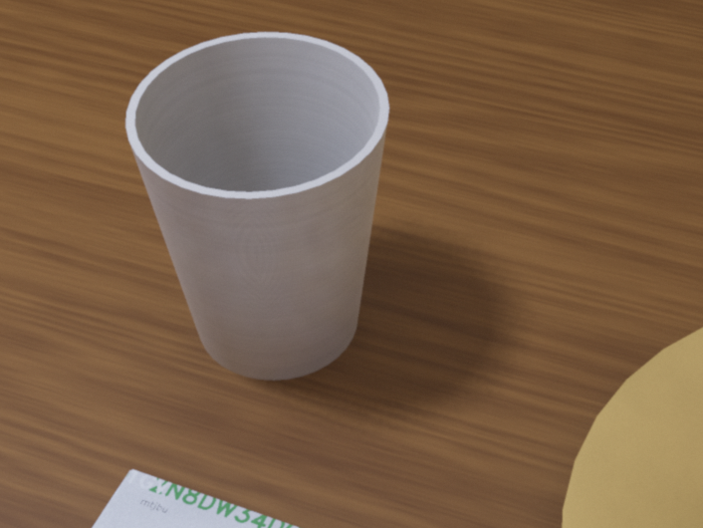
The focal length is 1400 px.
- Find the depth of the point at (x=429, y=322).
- 53.7 cm.
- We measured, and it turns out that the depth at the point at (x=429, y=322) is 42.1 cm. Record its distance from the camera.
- 42.1 cm.
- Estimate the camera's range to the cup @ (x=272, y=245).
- 35.7 cm.
